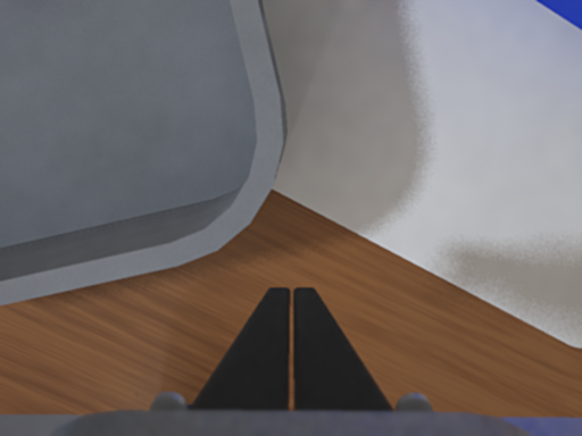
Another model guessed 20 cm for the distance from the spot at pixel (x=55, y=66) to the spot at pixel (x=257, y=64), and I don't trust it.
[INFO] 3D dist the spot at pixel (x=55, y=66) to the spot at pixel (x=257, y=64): 12.6 cm
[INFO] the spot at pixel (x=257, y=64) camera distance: 13.7 cm
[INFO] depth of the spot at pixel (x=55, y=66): 21.4 cm
